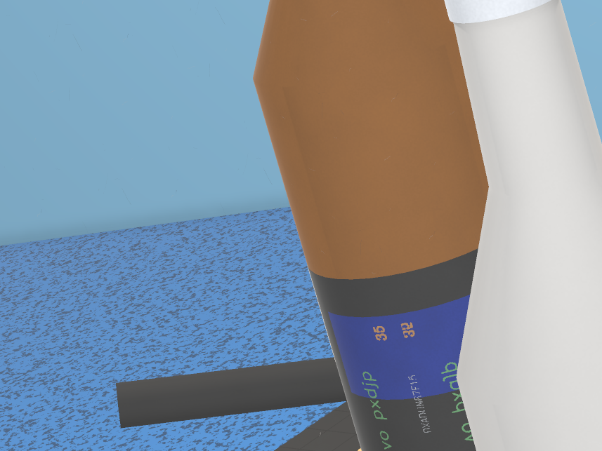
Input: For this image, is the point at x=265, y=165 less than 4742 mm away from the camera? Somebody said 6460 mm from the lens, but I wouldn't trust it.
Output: Yes
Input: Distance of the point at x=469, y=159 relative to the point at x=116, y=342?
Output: The distance is about 2618 mm.
